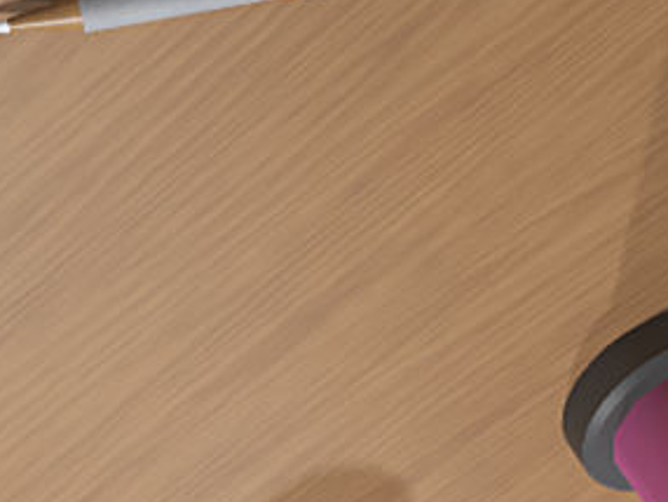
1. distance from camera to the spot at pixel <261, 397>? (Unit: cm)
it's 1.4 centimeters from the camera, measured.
1.4 centimeters can't be right. It looks like about 34.5 centimeters.
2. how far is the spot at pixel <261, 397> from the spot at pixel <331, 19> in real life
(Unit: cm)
14.3 centimeters
